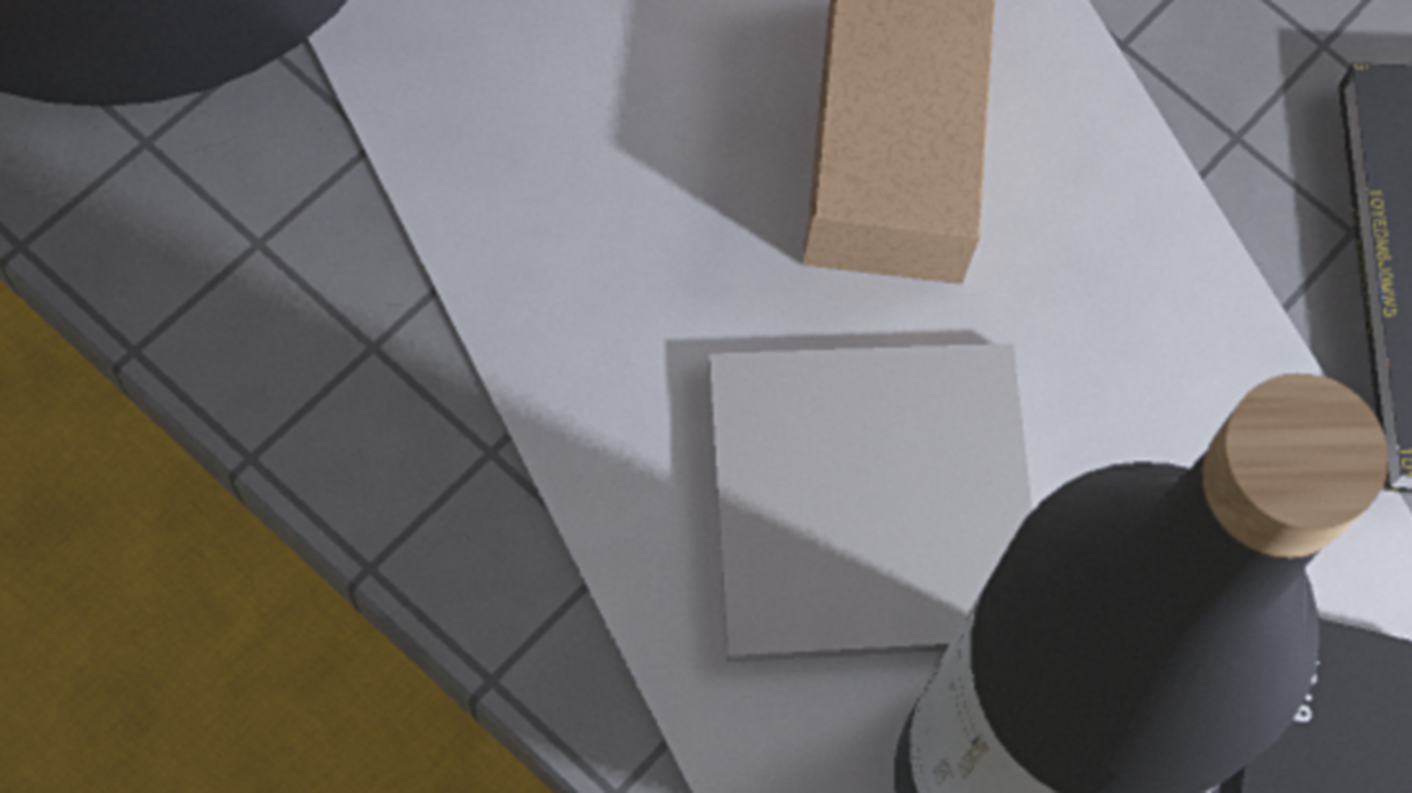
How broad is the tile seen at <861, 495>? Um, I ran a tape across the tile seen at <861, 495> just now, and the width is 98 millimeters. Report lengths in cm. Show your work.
Real span = 9.8 cm (as stated)
No estimate is needed, so the answer is 9.8 cm.
